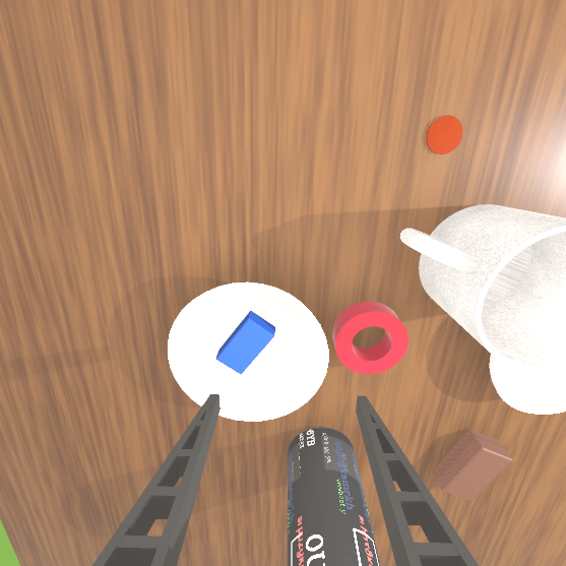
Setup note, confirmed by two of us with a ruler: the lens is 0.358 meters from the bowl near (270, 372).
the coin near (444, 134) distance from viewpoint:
0.272 meters
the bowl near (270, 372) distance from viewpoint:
0.358 meters
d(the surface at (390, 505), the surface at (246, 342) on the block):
0.204 meters
